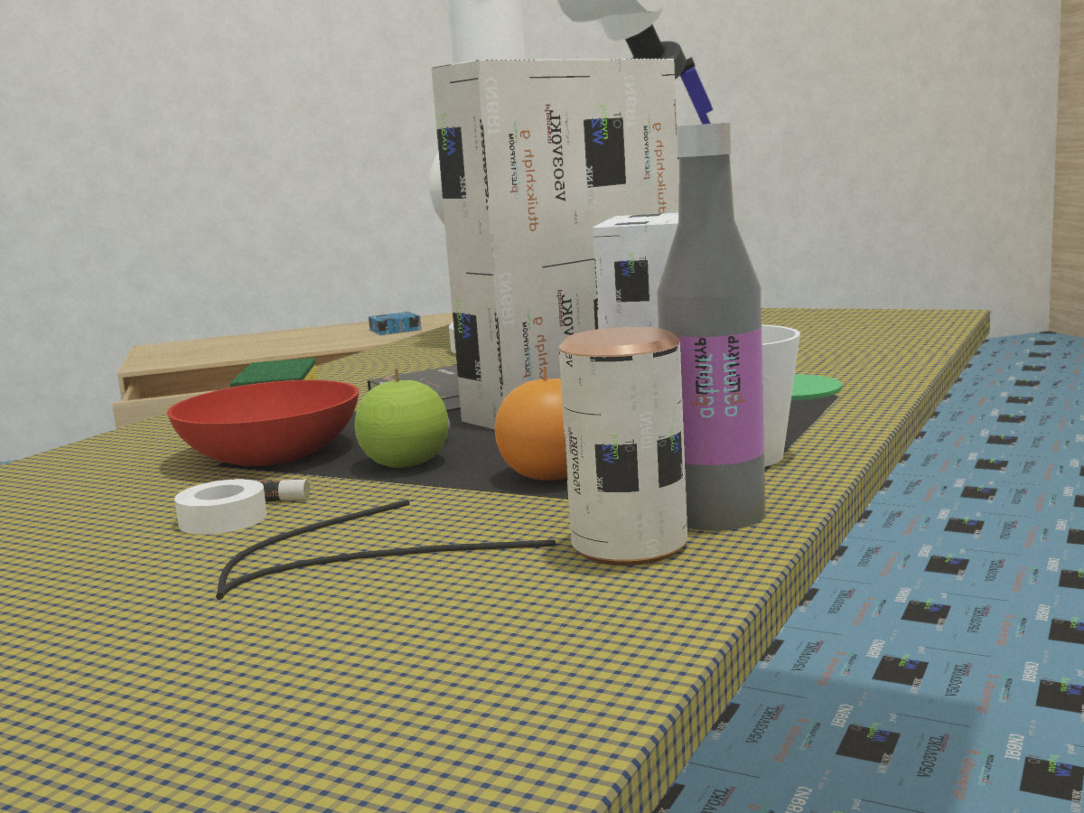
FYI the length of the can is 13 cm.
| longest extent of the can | 13 cm |
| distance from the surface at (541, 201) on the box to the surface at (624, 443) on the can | 37 cm |
